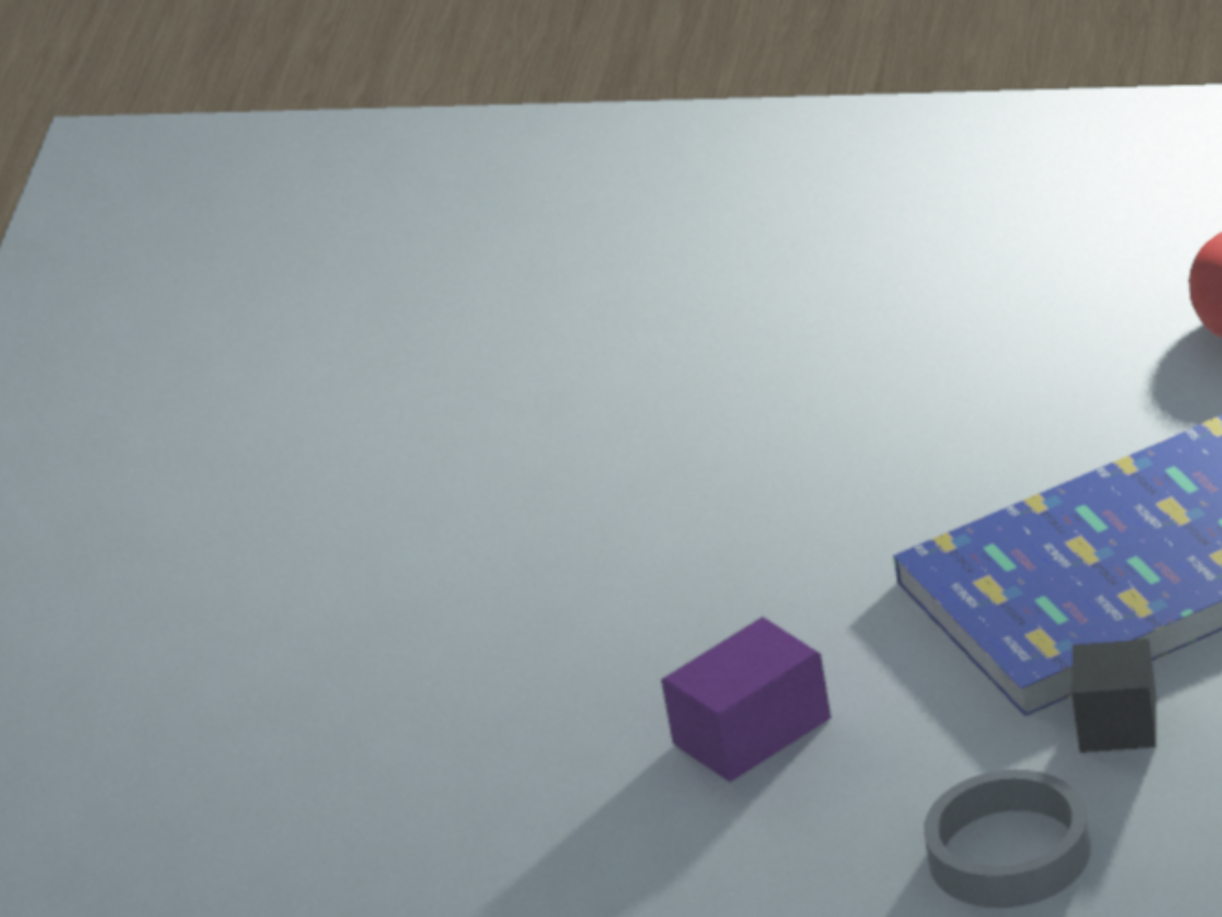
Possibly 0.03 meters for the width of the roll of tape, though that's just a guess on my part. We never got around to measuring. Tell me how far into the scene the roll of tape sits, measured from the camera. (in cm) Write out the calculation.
Real size ≈ 8.9 cm
Endpoints: (928, 850), (1086, 826)
Size in the image = √((1086 - 928)² + (850 - 826)²) = 160 px
Focal length ≈ 6260 px
Distance from the camera = focal length × real size / size in the image = 6260 × 8.9 / 160 = 348.2 cm
